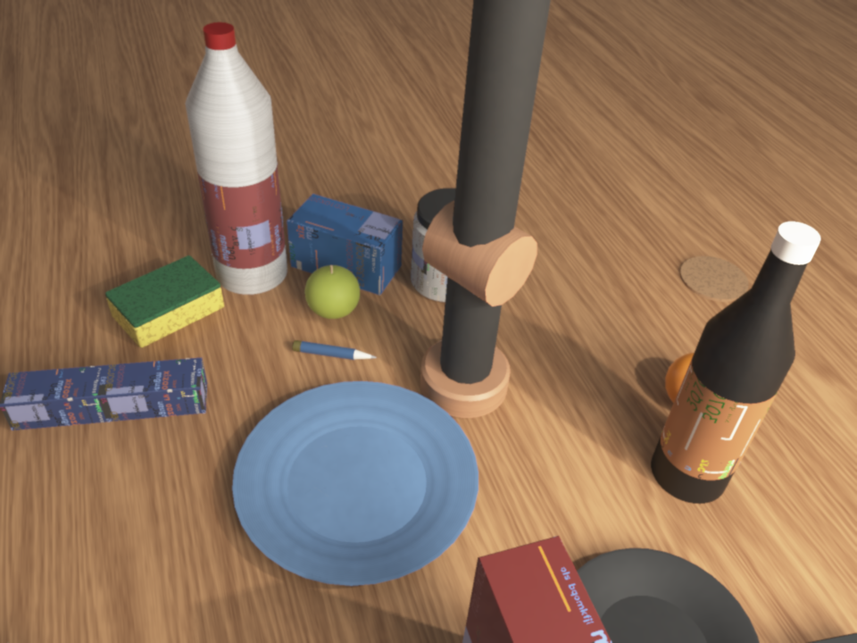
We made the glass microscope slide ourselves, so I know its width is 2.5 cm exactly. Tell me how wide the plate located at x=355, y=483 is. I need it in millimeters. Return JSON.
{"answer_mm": 231}

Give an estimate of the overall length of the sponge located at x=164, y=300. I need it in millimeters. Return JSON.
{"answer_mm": 115}

